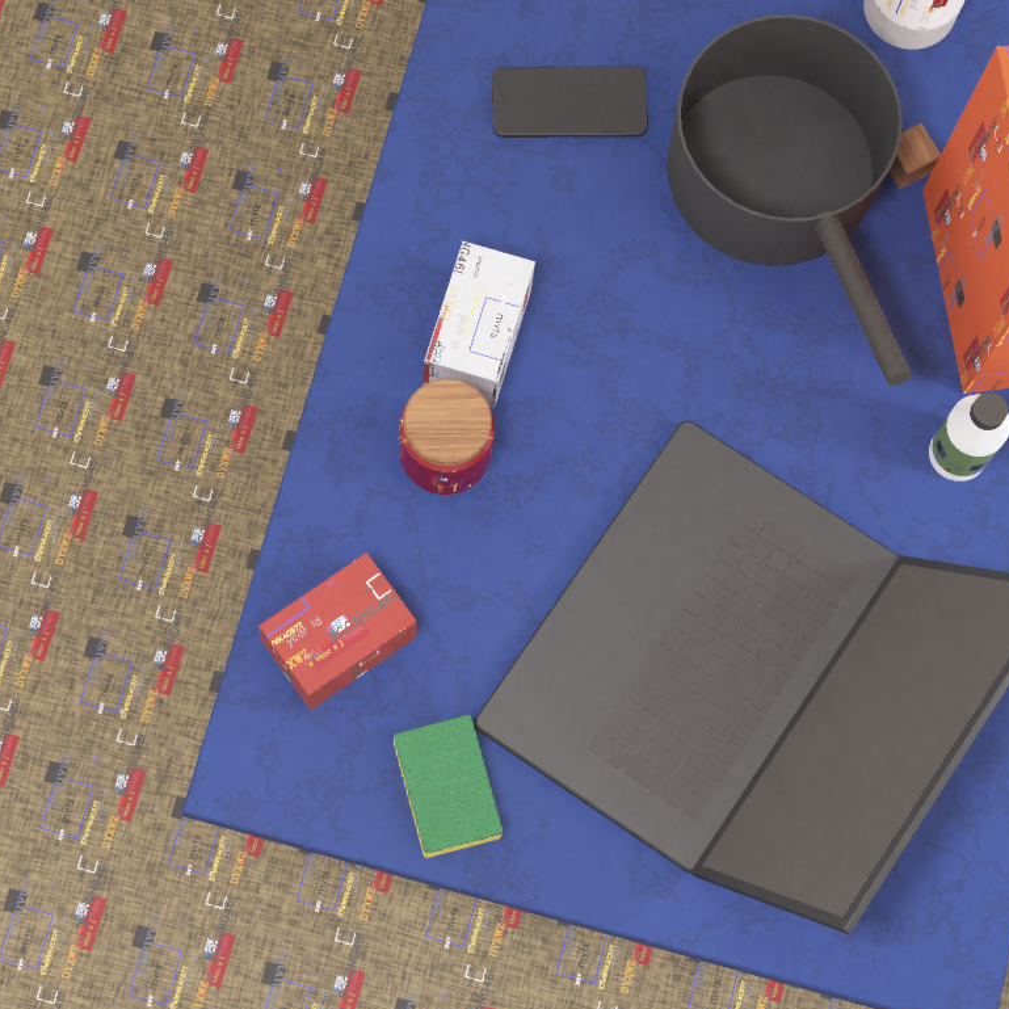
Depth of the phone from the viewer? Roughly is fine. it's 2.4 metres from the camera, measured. The range from the camera to the phone is 2.4 metres.
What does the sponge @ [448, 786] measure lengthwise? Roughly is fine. The true length of the sponge @ [448, 786], not its pixel size, is 0.1 metres.
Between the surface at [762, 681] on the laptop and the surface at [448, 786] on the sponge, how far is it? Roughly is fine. The vector from the surface at [448, 786] on the sponge to the surface at [762, 681] on the laptop has a length of 0.3 metres.
